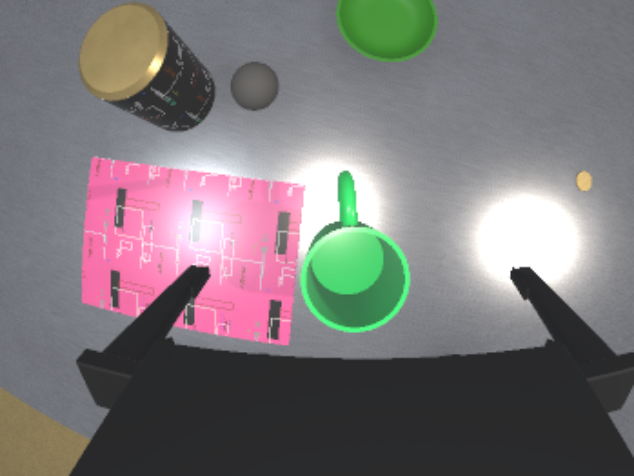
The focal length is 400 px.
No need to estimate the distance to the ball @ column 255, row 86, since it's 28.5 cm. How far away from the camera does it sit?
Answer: 28.5 cm
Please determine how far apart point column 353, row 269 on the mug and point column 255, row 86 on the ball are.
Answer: approx. 16.7 cm
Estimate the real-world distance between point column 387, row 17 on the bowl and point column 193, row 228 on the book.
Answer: approx. 24.9 cm
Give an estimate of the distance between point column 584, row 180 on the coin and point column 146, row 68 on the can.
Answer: approx. 38 cm
